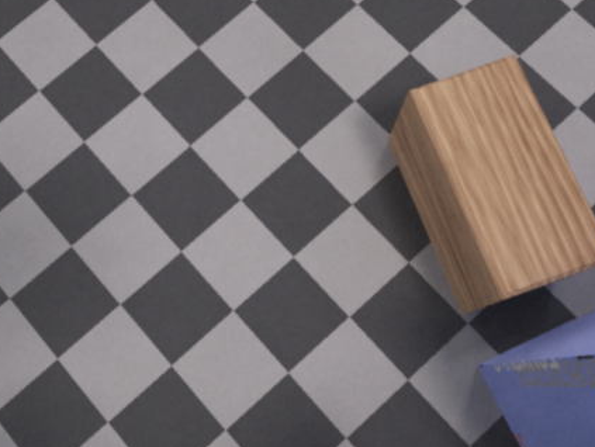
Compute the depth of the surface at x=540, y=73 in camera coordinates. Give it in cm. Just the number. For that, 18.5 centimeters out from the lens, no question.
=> 18.5
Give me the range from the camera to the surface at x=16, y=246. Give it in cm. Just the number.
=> 17
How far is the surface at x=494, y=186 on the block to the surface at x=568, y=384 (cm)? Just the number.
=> 4.5
